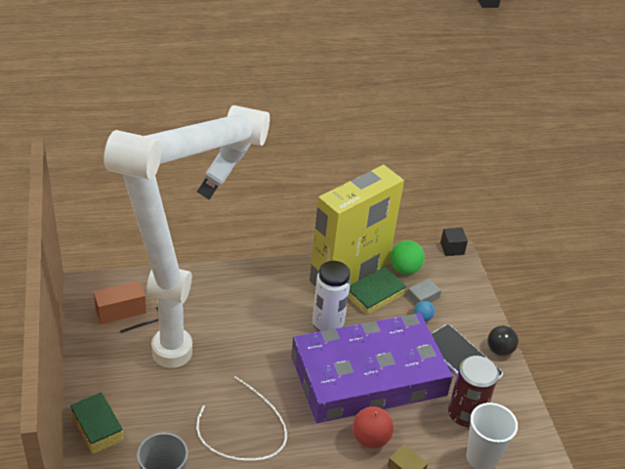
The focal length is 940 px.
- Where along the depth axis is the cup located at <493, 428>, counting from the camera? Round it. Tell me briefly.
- Relative to the camera, the cup located at <493, 428> sits at a depth of 158 centimeters.
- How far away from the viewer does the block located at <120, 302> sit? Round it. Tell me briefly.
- The range from the camera to the block located at <120, 302> is 173 centimeters.
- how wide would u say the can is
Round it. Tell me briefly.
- The true width of the can is 6 centimeters.
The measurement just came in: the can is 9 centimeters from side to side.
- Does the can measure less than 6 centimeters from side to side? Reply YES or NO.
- NO
